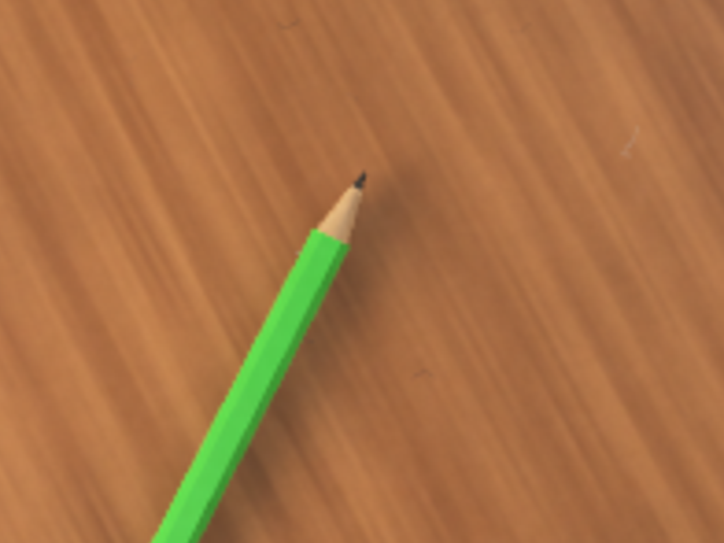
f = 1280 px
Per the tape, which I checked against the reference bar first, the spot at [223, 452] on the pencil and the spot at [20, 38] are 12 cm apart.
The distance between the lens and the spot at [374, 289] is 33.7 cm.
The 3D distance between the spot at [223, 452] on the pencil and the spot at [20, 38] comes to 12 cm.
